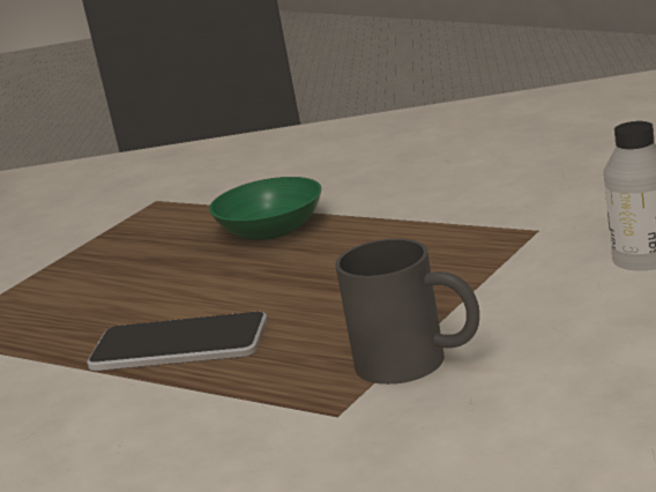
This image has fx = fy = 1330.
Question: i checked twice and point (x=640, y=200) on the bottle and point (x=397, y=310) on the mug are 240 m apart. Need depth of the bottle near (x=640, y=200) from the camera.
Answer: Roughly 1057 millimeters.

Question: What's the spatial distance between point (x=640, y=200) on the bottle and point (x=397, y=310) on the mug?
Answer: It looks closer to 236 millimeters, so I'd double-check that 240 m.

